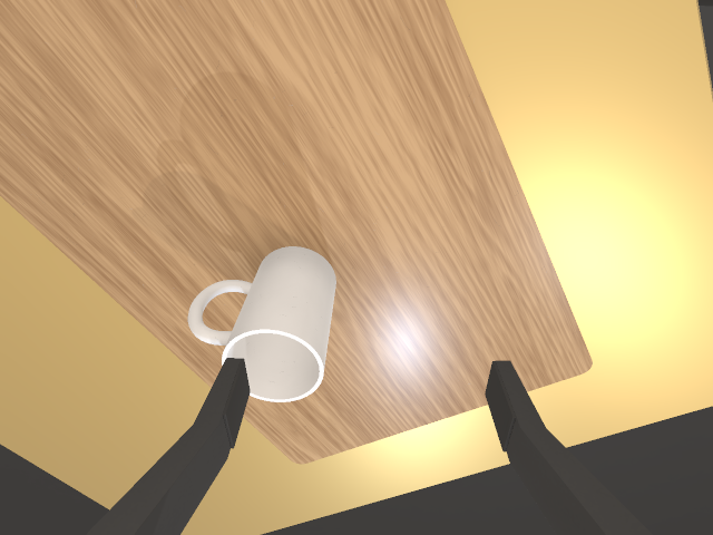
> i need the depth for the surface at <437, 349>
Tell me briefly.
412 mm or so.
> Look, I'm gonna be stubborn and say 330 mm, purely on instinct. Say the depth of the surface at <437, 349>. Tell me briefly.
About 412 mm.
